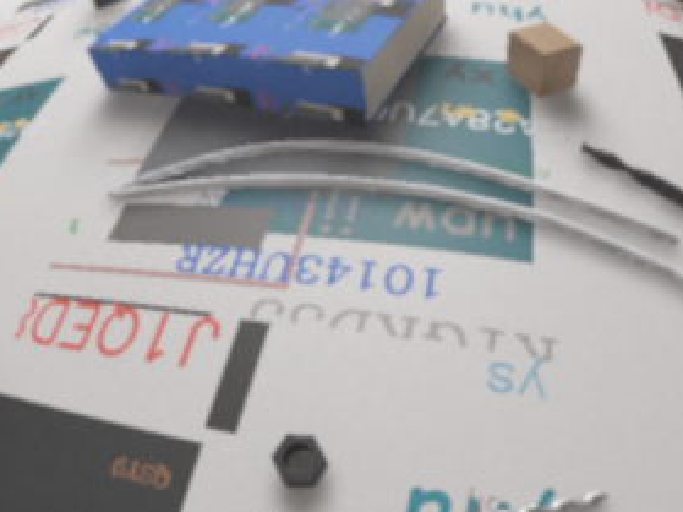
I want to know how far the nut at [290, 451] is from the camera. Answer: The camera is 17.2 cm from the nut at [290, 451].
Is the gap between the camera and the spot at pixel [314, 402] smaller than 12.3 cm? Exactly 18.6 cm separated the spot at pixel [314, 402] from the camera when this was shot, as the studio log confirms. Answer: nope
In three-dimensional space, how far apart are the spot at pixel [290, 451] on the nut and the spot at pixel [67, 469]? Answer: 9 cm
